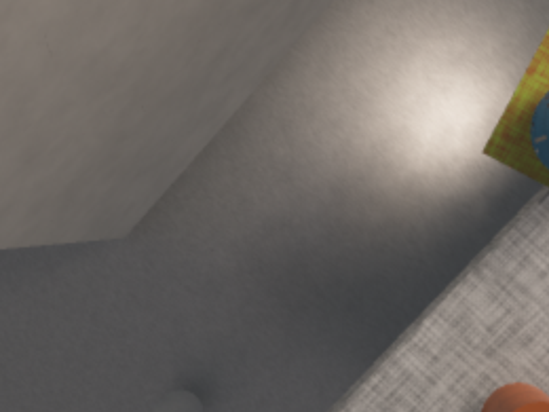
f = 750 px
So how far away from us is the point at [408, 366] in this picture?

50.8 centimeters

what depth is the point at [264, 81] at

145.7 centimeters

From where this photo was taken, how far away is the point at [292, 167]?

145.1 centimeters

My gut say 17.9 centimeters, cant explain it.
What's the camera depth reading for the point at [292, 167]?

145.1 centimeters

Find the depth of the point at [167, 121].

110.9 centimeters

